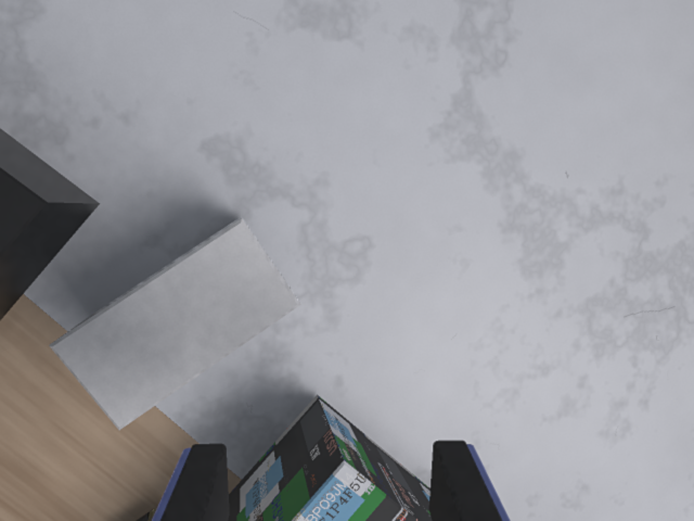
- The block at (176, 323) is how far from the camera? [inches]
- Around 7.2 inches.
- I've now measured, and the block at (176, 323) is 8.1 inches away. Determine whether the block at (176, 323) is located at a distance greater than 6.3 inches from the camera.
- Yes.
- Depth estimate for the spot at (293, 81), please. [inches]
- The camera is 10.2 inches from the spot at (293, 81).
